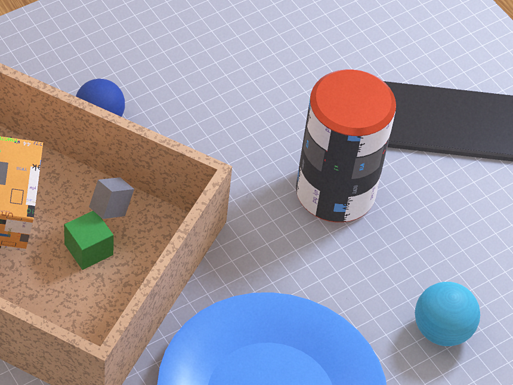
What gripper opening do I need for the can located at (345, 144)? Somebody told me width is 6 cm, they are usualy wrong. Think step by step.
Distance ≈ 124.7 cm
Endpoints: (303, 139), (385, 152)
Apparent size = √((385 − 303)² + (152 − 139)²) = 83 px
Focal length ≈ 1600 px
Real size = distance × apparent size ÷ focal length = 124.7 × 83 ÷ 1600 = 6.5 cm
